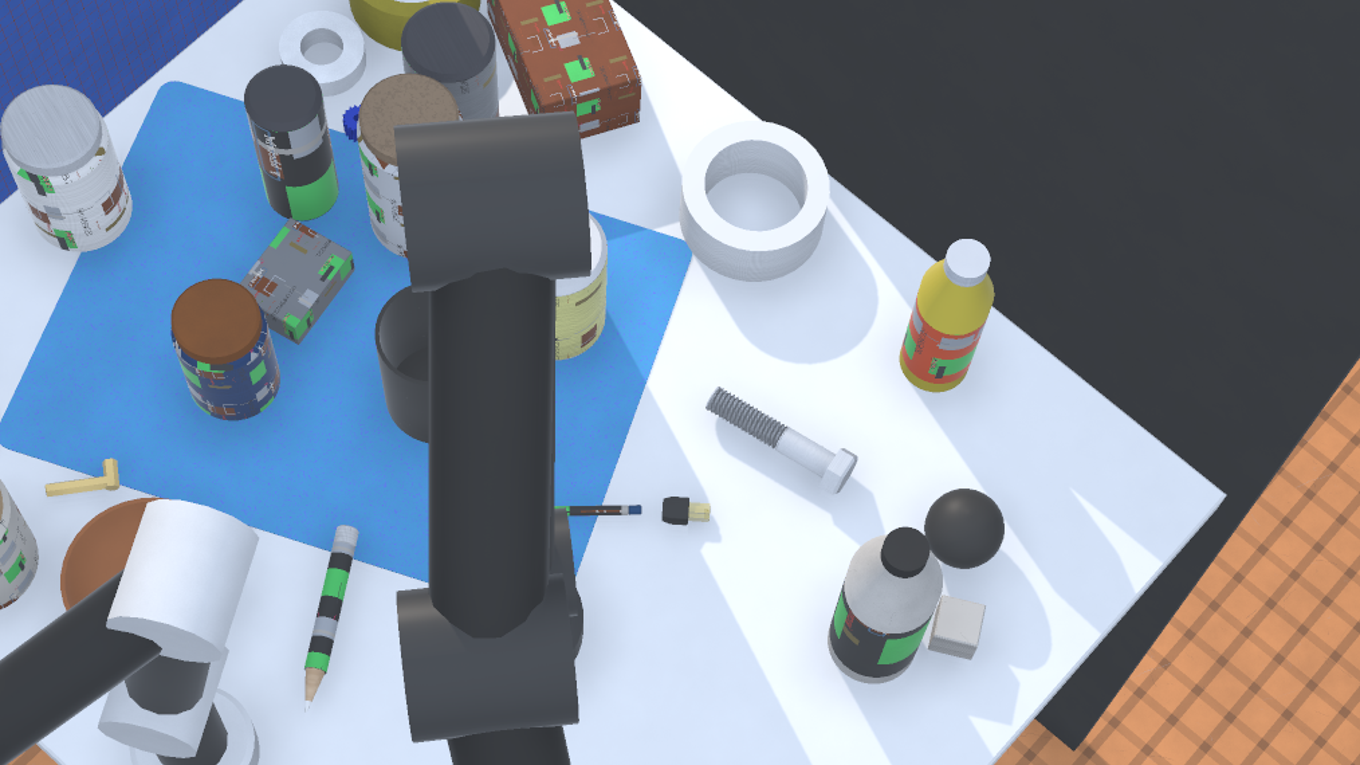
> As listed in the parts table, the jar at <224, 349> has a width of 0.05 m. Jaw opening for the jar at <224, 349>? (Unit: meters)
Using the given value, 0.05 m.
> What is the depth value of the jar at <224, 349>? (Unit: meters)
1.25 m from the camera.
